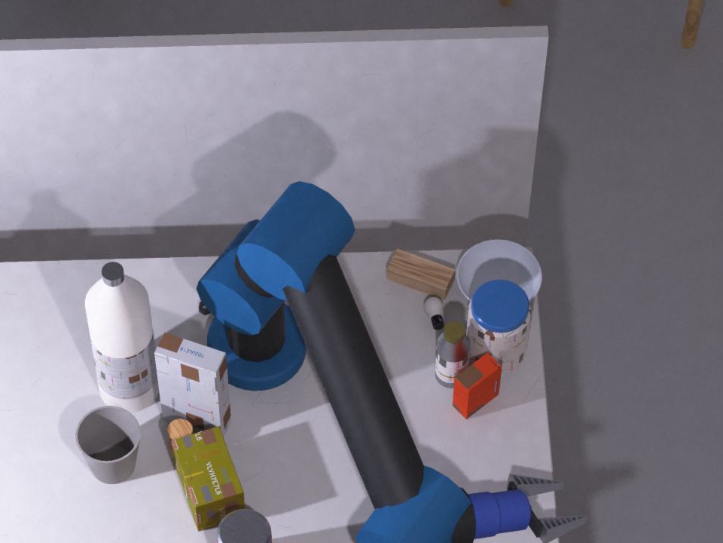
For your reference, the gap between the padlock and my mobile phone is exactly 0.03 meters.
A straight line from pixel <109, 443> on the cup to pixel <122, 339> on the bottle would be 0.2 meters long.
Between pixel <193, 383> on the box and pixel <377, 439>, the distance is 0.31 meters.
